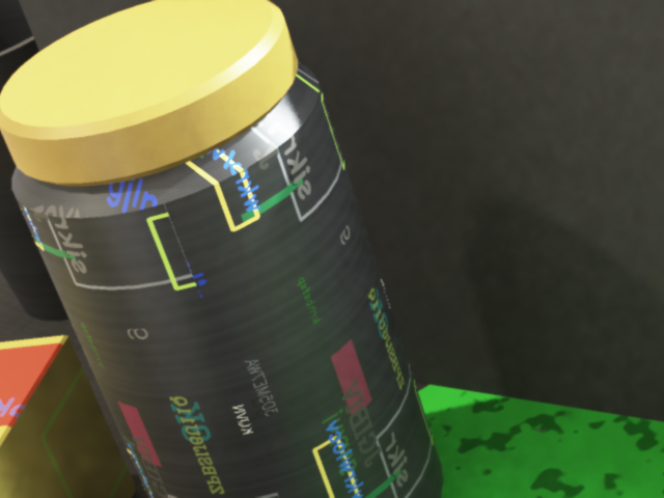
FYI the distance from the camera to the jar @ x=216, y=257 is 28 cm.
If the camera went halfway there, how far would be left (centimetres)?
14 cm.
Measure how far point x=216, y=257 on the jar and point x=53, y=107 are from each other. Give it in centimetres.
About 3.9 cm.
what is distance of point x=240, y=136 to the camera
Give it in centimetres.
About 27.9 cm.
